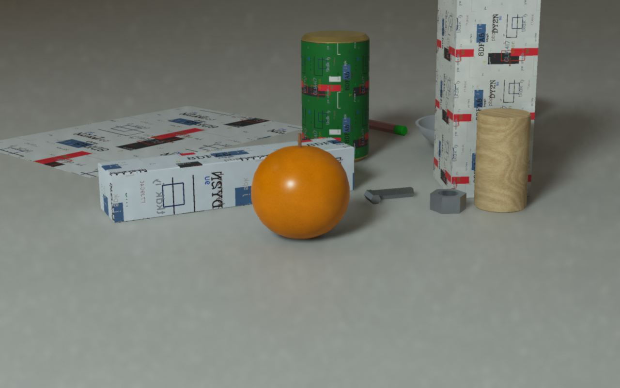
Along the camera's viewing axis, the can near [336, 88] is 92.6 cm out.
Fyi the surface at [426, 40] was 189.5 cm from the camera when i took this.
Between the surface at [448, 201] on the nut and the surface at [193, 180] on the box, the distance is 20.5 cm.
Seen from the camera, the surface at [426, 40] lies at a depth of 189.5 cm.
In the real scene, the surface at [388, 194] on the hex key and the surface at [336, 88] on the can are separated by 14.6 cm, point to point.
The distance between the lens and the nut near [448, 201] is 78.6 cm.
